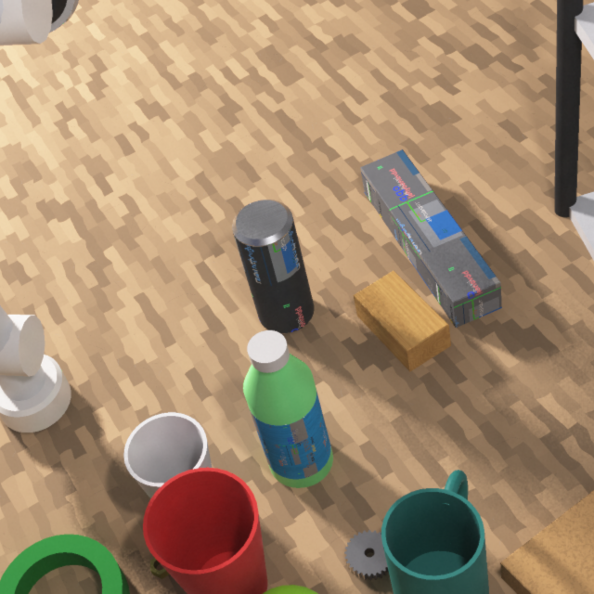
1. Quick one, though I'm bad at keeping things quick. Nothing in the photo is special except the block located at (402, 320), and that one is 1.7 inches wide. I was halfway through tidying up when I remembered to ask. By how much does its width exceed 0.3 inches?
1.4 inches
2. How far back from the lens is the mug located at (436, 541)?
About 29.5 inches
